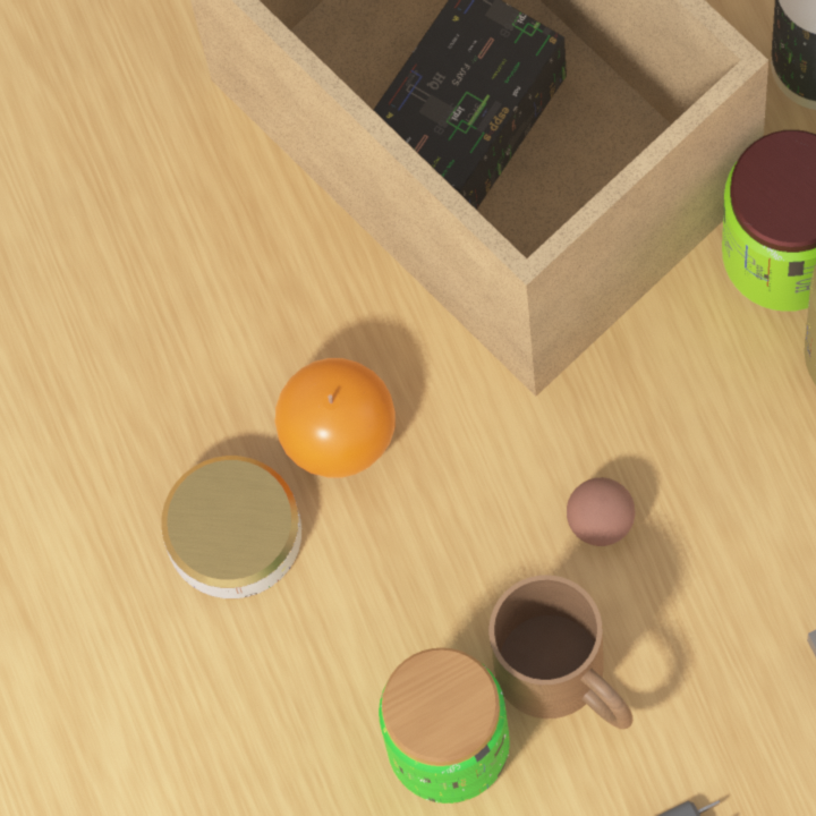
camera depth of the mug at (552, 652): 2.76 m
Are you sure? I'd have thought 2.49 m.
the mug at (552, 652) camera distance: 2.76 m
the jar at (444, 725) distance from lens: 2.63 m
